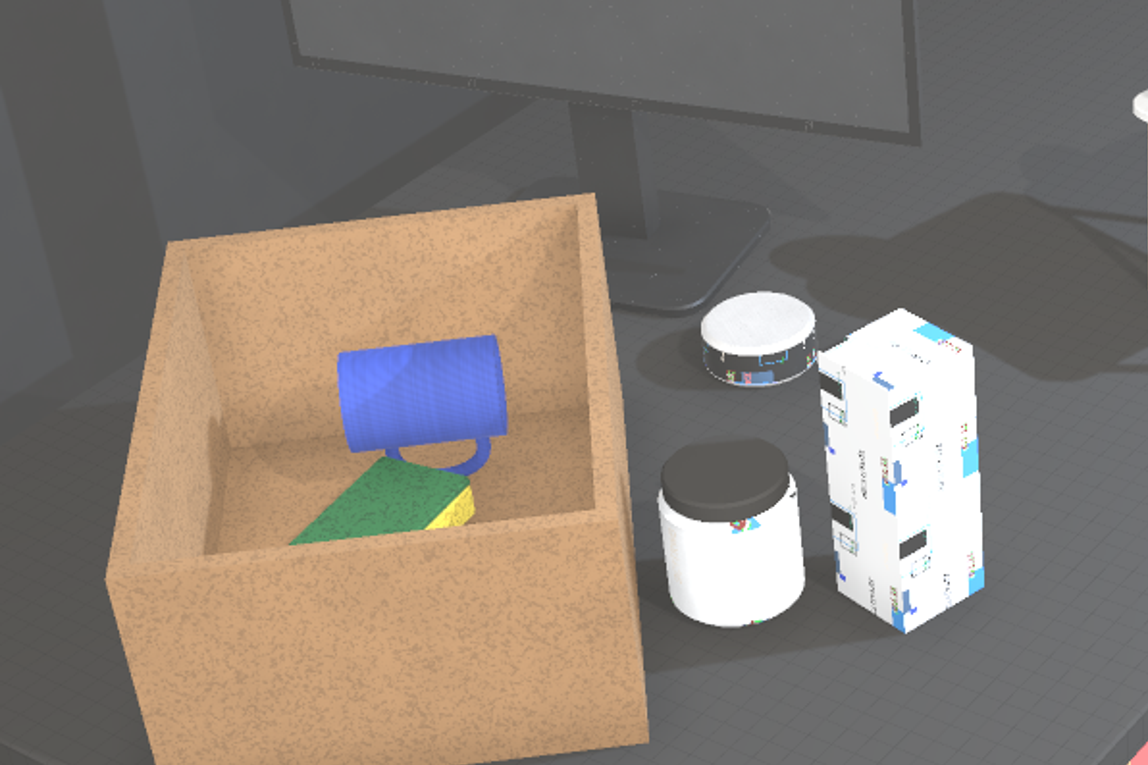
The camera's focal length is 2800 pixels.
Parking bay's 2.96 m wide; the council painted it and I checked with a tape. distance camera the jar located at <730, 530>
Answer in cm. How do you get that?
True size ≈ 8.6 cm
Endpoints: (664, 537), (798, 524)
Size in pixels = √((798 - 664)² + (537 - 524)²) = 135 px
Depth = focal length × true size / size in pixels = 2800 × 8.6 / 135 = 178.4 cm
